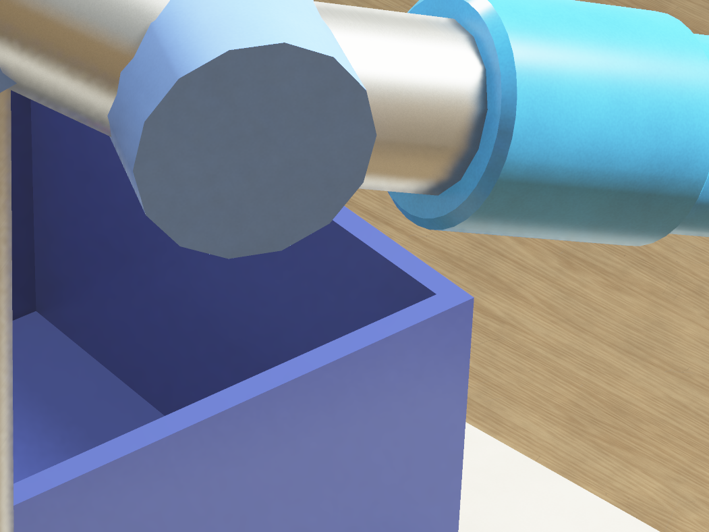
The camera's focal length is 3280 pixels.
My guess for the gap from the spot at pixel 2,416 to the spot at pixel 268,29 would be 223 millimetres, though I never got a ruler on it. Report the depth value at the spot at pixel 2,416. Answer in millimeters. Around 943 millimetres.
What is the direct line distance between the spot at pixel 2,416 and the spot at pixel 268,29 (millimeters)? Around 171 millimetres.
